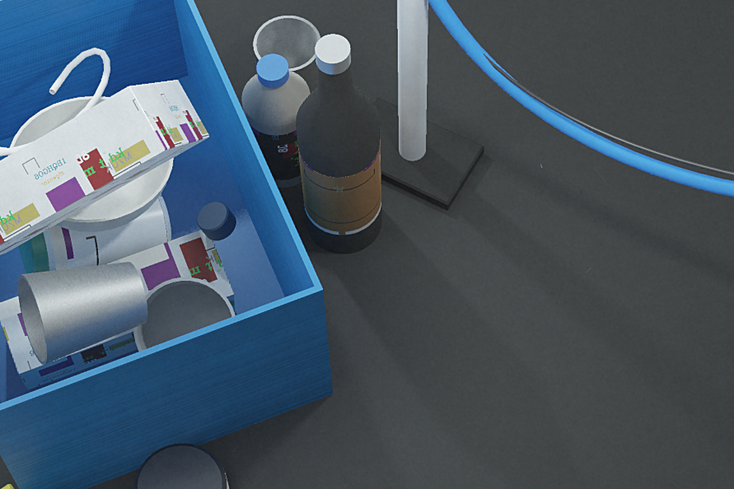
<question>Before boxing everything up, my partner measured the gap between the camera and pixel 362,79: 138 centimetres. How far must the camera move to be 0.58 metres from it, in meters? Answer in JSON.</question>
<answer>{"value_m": 0.8}</answer>
